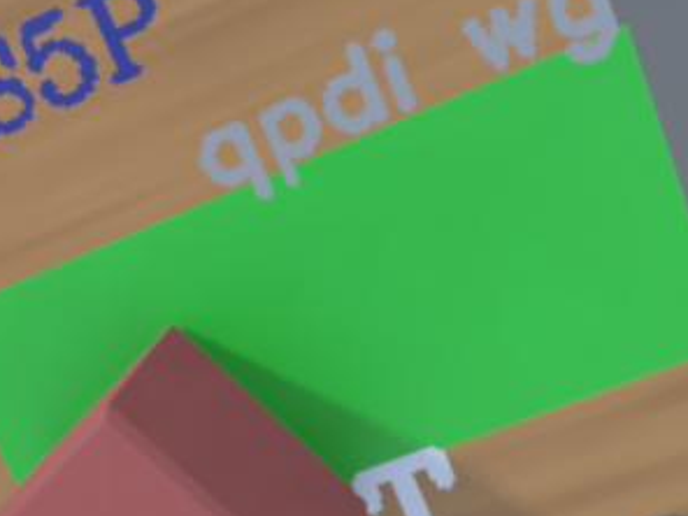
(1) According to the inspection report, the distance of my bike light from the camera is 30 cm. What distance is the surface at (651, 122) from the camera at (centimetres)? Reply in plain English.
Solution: Relative to the camera, the surface at (651, 122) sits at a depth of 15.2 cm.
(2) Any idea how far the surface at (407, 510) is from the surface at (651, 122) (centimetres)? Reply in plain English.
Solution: The 3D distance between the surface at (407, 510) and the surface at (651, 122) comes to 8 cm.
